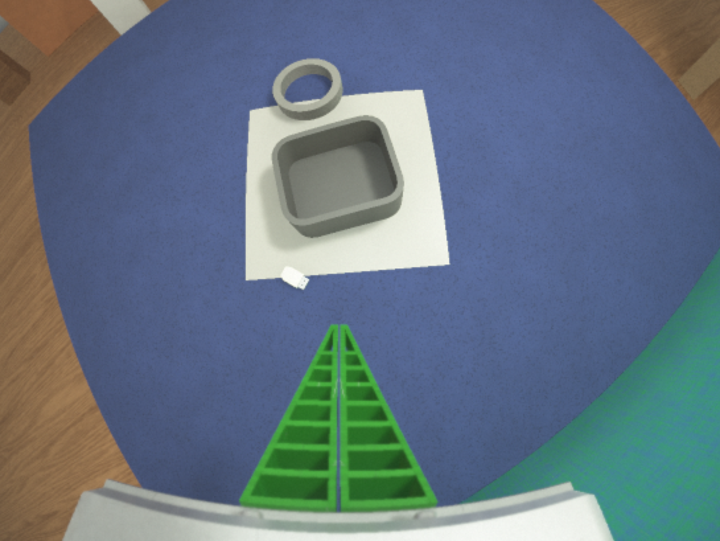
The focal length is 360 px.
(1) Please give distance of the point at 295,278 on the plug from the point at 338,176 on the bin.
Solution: 5.6in.
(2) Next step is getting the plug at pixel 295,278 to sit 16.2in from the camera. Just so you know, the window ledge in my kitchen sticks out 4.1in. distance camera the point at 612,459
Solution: 13.5in.
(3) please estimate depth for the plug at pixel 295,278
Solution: 16.8in.
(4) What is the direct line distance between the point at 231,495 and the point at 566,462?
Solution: 18.9in.
